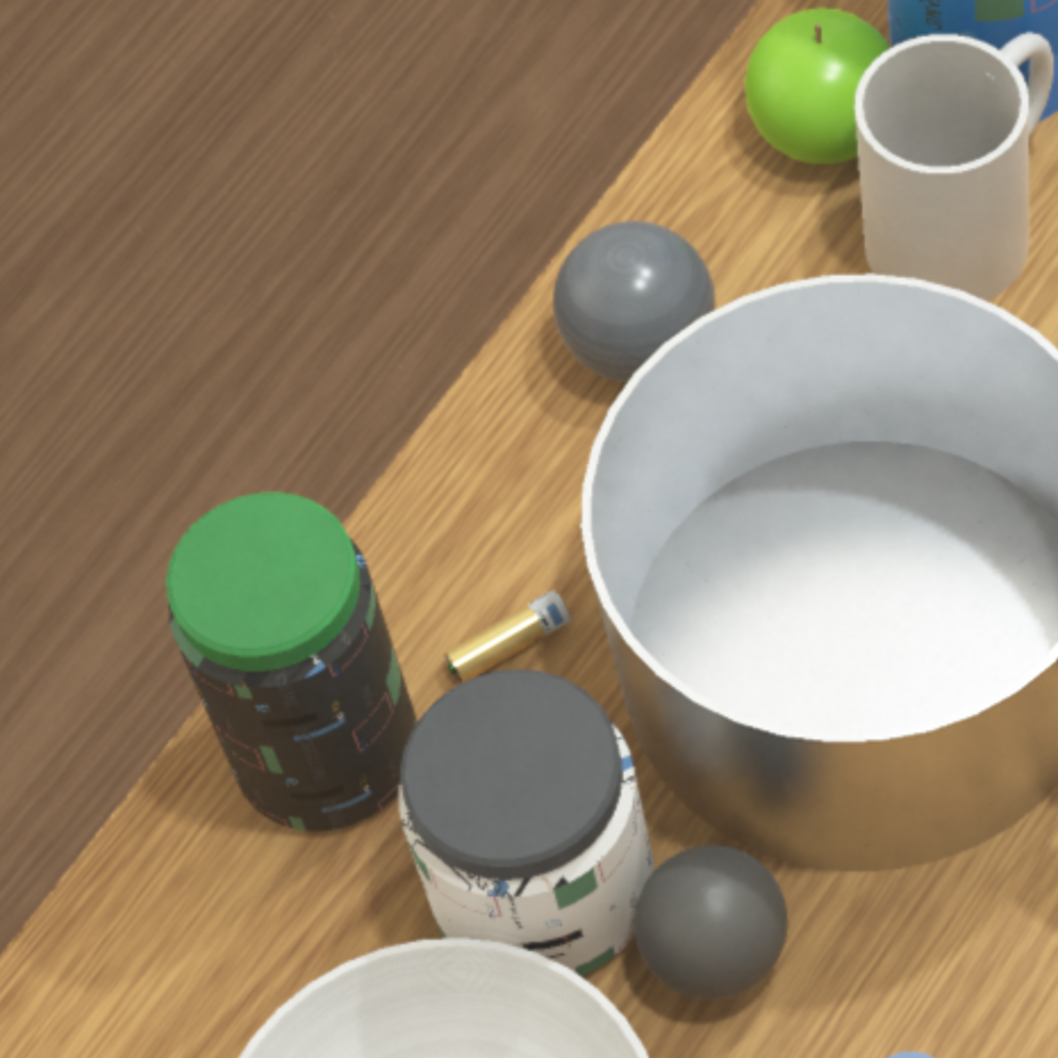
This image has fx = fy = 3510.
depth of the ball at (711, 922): 127 cm
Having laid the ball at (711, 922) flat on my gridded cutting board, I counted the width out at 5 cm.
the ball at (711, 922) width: 5 cm
